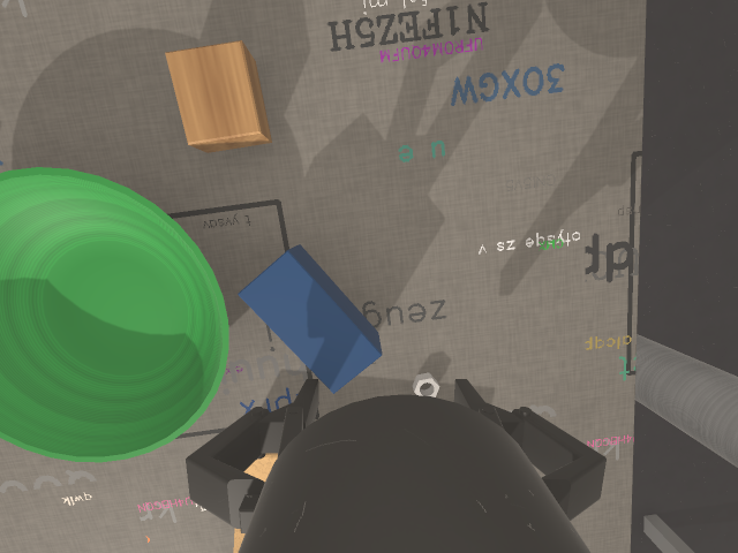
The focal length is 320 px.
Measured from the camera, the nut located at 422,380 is 18.1 cm away.
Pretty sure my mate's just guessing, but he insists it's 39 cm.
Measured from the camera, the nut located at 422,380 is 18.1 cm away.
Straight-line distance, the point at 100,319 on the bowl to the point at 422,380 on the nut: 17.7 cm.
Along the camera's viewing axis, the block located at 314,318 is 14.6 cm out.
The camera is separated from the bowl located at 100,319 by 17.1 cm.
